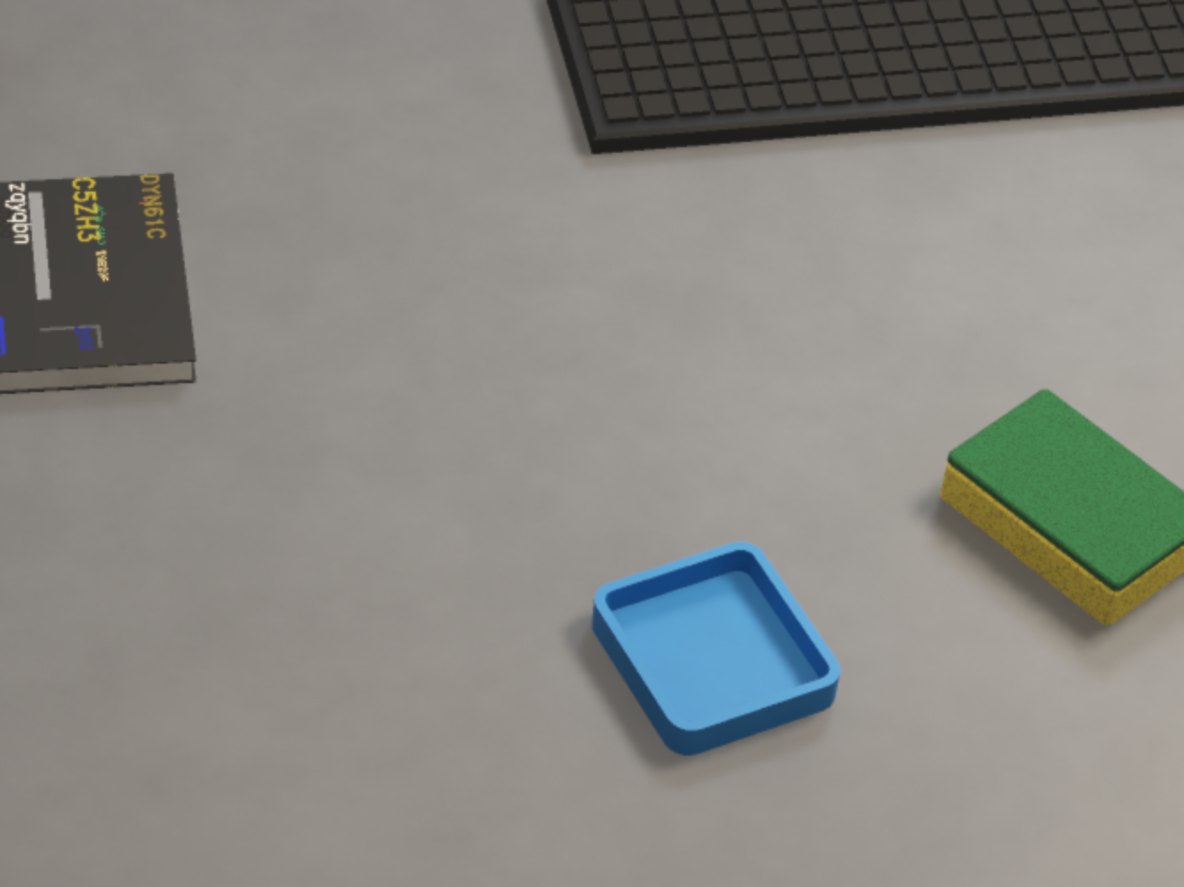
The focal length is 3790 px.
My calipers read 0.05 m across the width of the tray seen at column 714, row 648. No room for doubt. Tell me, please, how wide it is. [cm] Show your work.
Real size ~ 5.0 cm (your figure)
Answer: 5.0 cm
